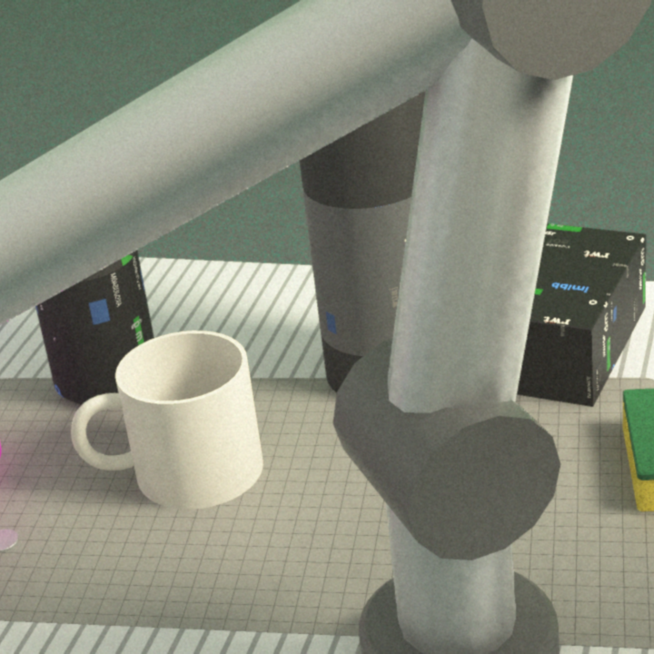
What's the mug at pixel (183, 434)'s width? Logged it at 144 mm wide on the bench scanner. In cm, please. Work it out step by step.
True size ≈ 14.4 cm (from the question)
So the width is 14.4 cm.
